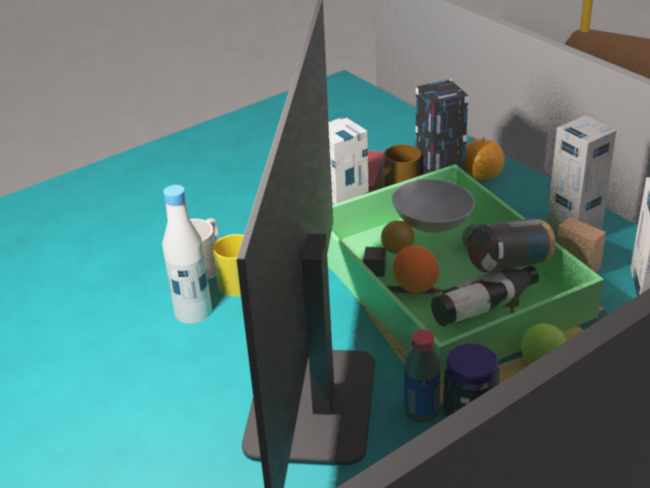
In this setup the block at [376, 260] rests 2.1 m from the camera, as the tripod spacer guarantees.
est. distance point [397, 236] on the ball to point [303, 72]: 0.62 m
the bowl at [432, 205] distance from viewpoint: 2.22 m
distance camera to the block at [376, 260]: 2.1 m
